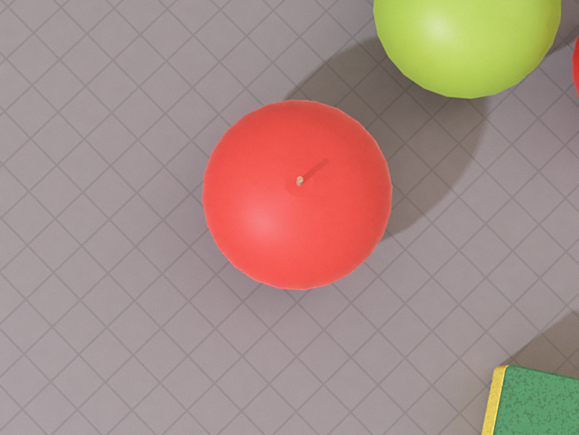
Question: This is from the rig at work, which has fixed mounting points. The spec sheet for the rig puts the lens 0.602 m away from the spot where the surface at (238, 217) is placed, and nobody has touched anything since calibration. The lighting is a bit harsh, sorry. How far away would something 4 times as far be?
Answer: 2.408 m

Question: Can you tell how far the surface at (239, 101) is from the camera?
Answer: 0.673 m

